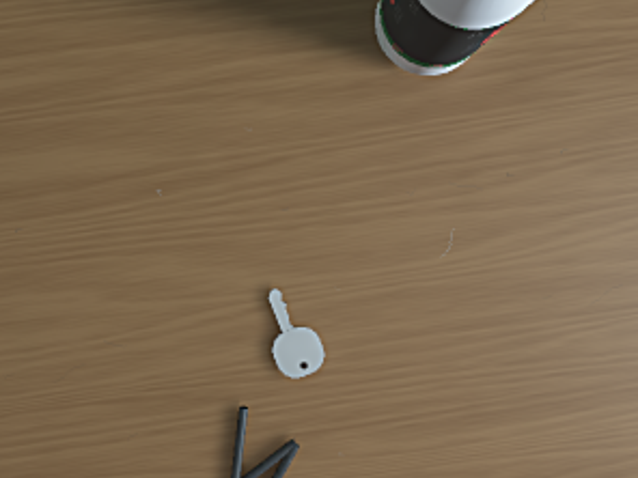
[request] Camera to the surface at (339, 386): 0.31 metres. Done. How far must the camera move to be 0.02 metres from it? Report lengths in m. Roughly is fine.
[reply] It works out to 0.29 metres.
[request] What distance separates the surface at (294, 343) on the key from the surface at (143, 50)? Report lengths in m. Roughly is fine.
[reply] 0.17 metres
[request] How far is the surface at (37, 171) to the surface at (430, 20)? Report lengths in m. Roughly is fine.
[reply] It comes to 0.2 metres.
